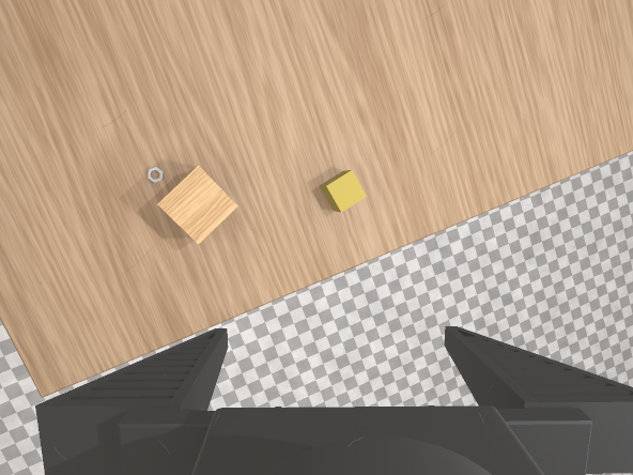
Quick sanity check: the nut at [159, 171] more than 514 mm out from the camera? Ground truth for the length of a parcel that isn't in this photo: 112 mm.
no
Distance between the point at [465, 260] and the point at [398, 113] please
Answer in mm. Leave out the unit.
934
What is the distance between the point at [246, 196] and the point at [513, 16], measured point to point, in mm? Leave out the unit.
345
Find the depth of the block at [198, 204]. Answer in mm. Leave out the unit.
391
